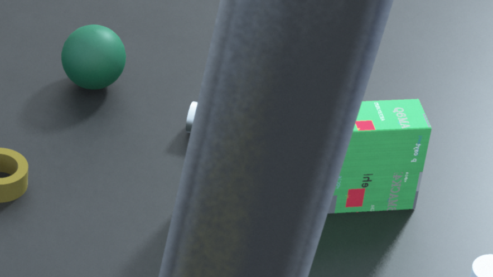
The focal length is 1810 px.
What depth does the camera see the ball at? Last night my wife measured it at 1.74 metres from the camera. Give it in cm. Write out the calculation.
Depth = 174.0 cm (given)
Answer: 174.0 cm
